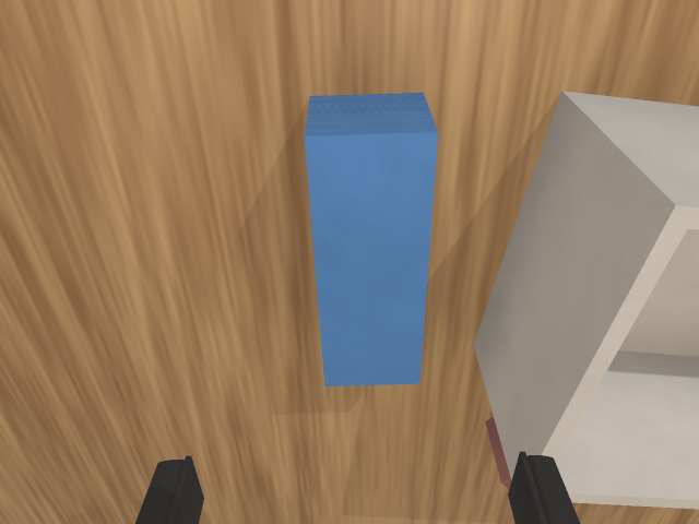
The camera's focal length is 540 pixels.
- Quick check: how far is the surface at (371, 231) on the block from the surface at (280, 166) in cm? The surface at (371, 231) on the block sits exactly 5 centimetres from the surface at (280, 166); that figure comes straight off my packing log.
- 5 cm
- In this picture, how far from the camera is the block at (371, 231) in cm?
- Depth: 18.4 cm.
